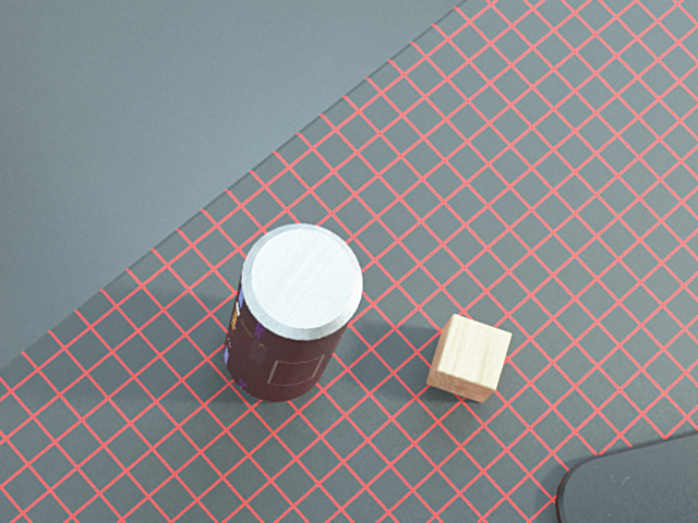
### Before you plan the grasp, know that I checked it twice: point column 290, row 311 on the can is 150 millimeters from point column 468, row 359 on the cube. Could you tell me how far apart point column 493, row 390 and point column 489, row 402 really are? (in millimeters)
30 millimeters

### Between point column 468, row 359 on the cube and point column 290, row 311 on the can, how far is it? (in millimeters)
150 millimeters

